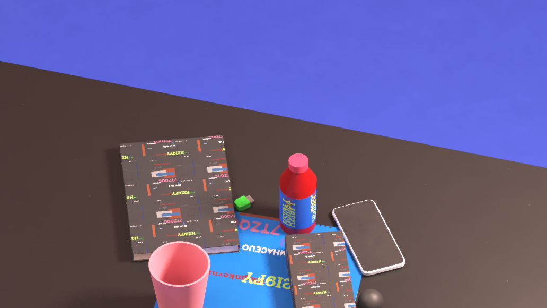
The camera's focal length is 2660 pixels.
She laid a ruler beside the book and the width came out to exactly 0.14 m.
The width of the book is 0.14 m.
